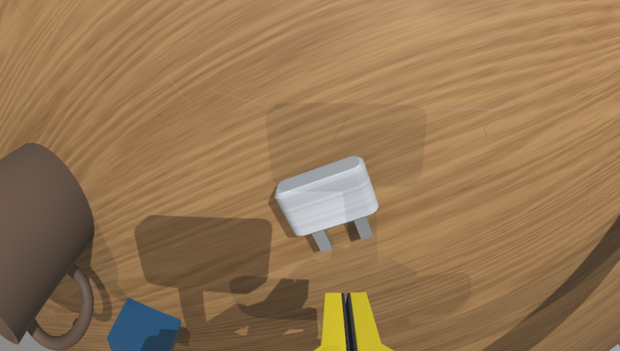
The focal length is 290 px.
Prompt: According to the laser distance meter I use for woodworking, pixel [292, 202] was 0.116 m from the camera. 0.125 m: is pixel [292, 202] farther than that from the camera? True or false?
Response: false

